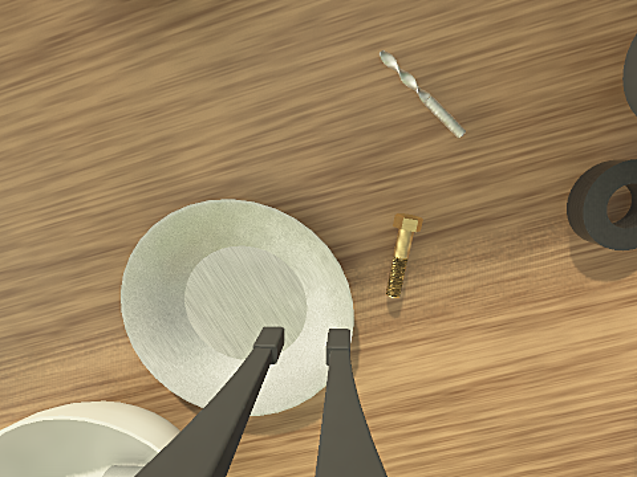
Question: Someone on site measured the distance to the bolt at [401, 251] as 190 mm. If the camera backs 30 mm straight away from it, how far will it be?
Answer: 220 mm

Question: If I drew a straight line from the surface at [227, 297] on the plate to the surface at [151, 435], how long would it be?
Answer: 88 mm

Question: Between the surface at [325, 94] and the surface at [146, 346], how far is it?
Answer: 193 mm

